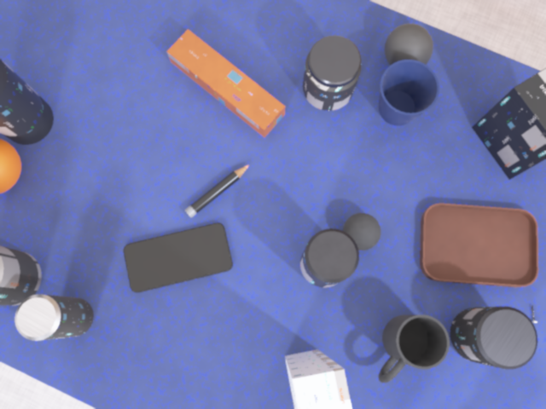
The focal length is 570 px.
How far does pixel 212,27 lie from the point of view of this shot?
approx. 873 mm

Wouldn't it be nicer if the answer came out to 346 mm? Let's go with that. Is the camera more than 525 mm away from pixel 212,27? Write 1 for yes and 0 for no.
1

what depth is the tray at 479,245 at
approx. 806 mm

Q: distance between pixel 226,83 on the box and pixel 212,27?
approx. 115 mm

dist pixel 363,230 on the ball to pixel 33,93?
approx. 487 mm

